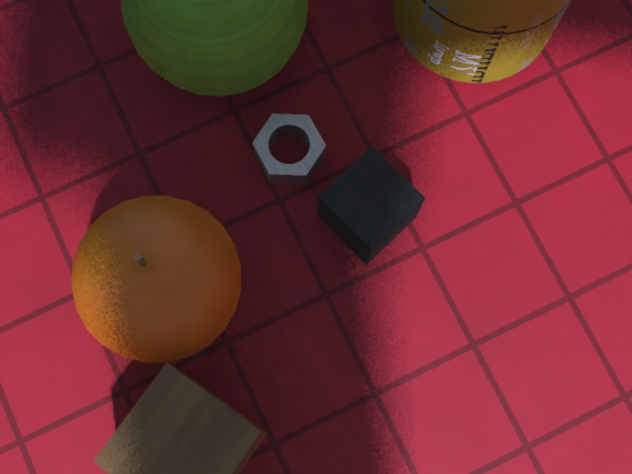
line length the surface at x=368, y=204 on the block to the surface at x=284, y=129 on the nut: 2 inches
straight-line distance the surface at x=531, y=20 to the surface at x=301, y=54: 4 inches
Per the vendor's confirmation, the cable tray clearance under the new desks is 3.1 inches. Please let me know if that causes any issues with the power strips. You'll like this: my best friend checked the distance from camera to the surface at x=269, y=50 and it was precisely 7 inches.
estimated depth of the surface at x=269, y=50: 7 inches
